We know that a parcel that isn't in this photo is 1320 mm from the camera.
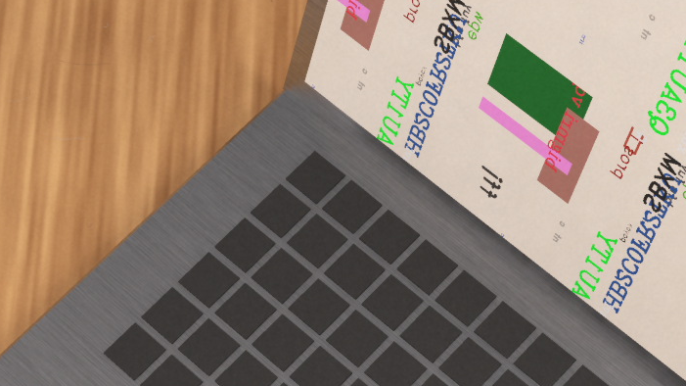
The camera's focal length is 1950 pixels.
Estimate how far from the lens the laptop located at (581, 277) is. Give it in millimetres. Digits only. 694
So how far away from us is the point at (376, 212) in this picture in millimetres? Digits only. 730
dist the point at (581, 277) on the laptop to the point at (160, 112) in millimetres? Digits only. 186
